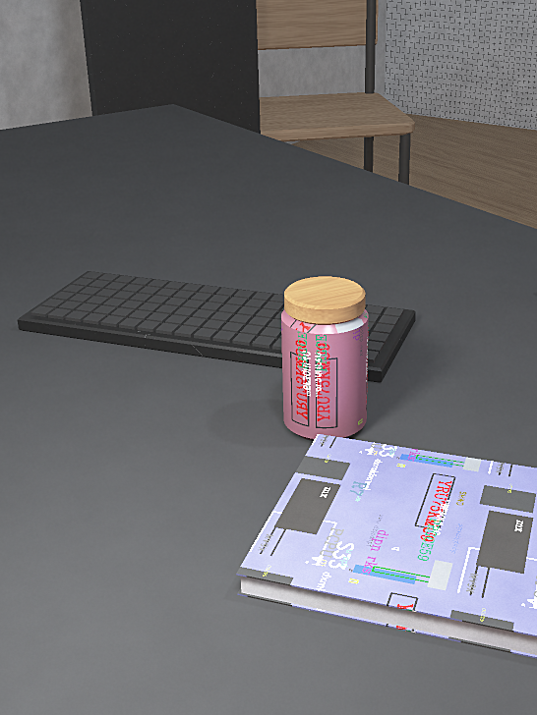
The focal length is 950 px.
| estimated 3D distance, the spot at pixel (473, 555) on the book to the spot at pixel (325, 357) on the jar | 18.3 cm |
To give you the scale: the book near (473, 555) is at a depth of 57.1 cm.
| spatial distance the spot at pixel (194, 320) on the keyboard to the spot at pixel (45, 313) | 14.5 cm |
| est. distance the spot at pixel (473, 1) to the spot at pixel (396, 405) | 382 cm |
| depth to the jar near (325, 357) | 68.2 cm |
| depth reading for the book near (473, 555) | 57.1 cm |
